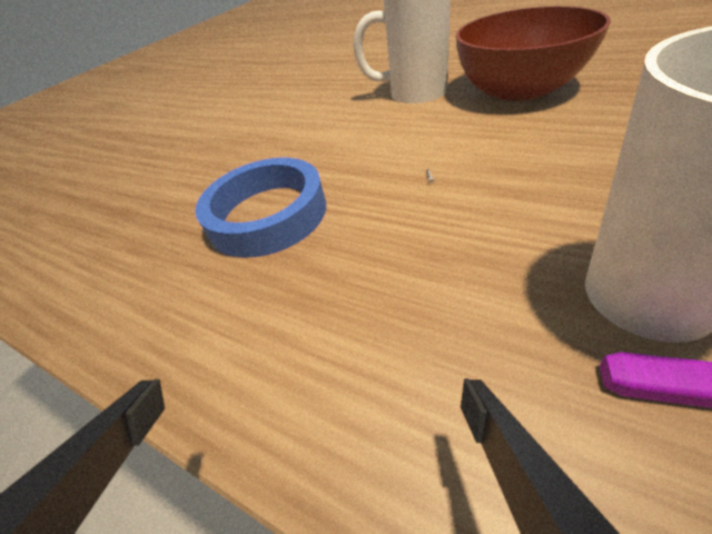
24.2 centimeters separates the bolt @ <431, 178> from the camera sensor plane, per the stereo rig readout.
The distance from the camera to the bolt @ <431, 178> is 24.2 centimeters.
